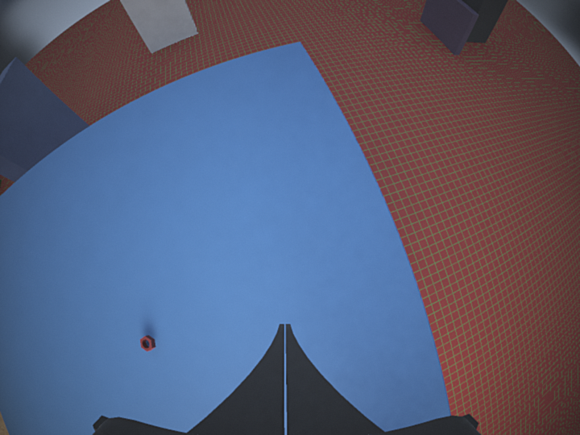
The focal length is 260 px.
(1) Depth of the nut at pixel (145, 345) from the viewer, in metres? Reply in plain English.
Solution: Estimated at 0.237 metres.
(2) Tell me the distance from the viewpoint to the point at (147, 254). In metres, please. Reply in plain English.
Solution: Around 0.27 metres.
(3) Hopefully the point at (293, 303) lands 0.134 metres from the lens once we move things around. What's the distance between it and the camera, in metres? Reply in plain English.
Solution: 0.246 metres from the camera.
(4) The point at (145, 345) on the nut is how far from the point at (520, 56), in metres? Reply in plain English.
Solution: They're about 3.007 metres apart.
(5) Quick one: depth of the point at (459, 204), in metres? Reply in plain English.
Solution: About 1.043 metres from the camera.
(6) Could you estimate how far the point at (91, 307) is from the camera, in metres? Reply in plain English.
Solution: It's about 0.256 metres away.
